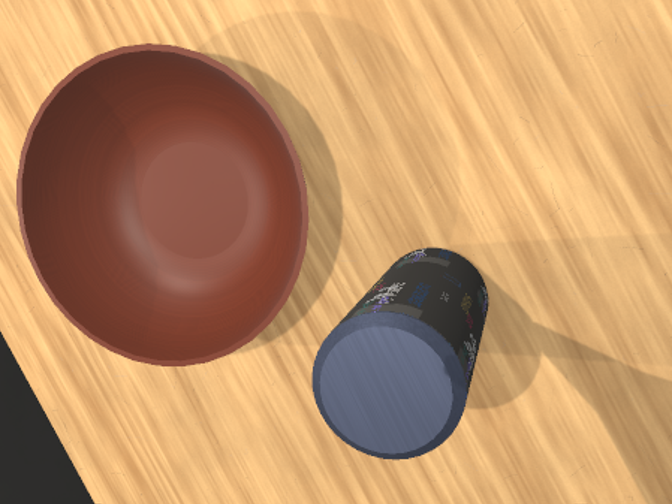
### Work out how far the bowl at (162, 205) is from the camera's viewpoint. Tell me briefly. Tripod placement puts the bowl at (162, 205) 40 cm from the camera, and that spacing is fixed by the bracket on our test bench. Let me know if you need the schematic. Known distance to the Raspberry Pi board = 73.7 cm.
I'll go with the given 40 cm.

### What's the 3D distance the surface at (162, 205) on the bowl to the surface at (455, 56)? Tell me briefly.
I get 16.8 cm.

